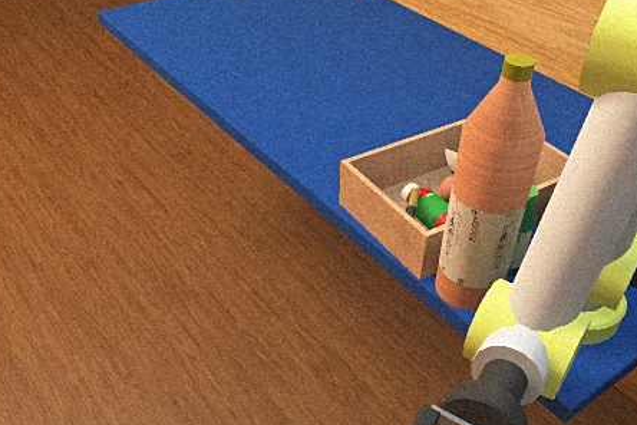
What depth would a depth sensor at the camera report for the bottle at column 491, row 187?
680 mm.
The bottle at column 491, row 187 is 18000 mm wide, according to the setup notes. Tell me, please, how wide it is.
I think there's been a mix-up: it looks like 83 mm, not 18000 mm.
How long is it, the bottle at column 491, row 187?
Around 312 mm long.
